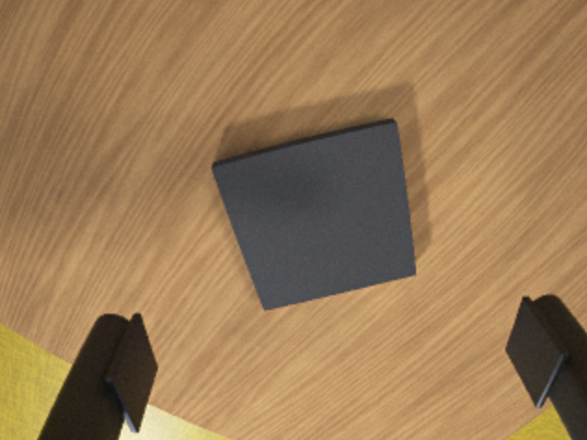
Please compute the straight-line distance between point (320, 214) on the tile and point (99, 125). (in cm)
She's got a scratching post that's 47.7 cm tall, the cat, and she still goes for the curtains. 9.7
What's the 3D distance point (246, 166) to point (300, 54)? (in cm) 4.7
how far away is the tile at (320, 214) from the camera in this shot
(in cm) 17
